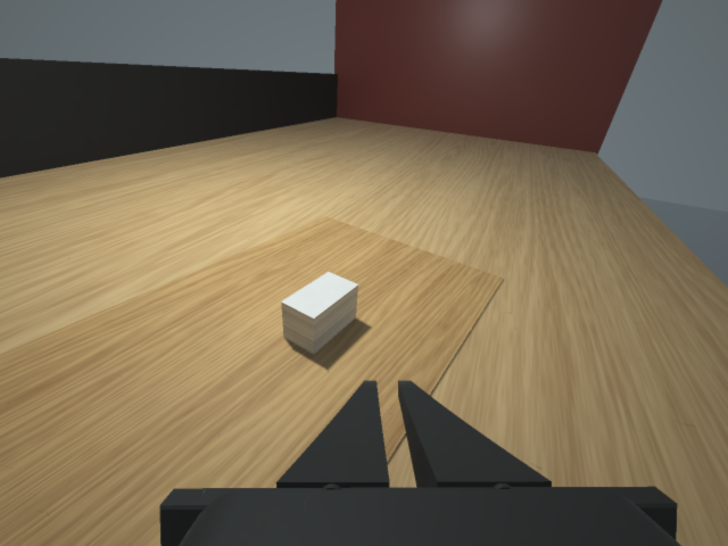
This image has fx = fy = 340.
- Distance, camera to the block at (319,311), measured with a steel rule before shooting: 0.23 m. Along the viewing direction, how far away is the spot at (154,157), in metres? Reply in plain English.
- The distance from the camera to the spot at (154,157) is 0.658 m.
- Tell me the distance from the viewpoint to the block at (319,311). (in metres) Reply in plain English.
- The camera is separated from the block at (319,311) by 0.23 m.
